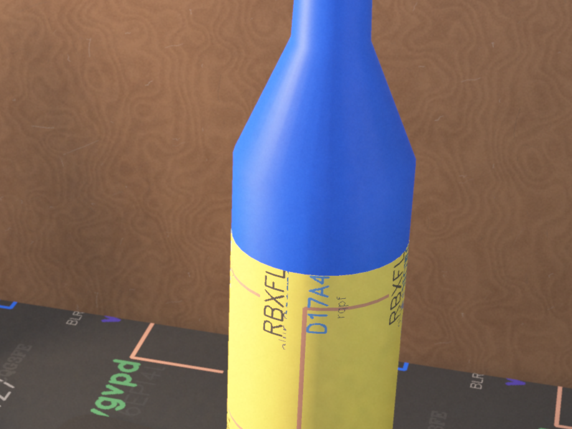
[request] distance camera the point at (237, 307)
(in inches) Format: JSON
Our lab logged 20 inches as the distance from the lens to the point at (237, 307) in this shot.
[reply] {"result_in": 20}
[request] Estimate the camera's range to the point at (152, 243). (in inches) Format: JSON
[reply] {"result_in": 27.9}
